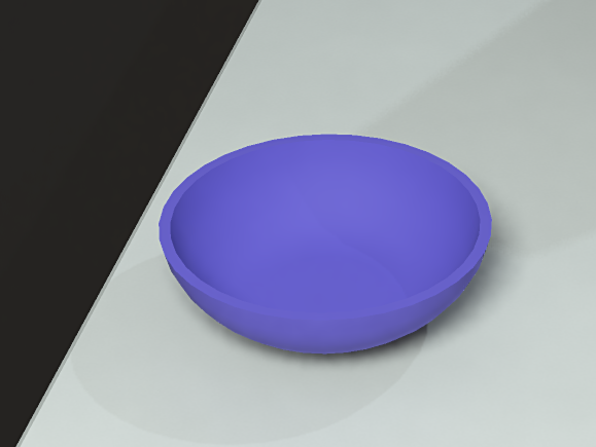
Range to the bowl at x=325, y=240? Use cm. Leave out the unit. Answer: 58.5
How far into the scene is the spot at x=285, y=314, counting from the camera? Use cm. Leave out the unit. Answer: 52.1
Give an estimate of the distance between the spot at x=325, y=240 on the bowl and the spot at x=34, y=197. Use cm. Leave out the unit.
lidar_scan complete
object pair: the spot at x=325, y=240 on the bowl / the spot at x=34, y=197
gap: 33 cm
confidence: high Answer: 33
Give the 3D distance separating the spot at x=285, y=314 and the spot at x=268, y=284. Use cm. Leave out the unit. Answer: 4.5
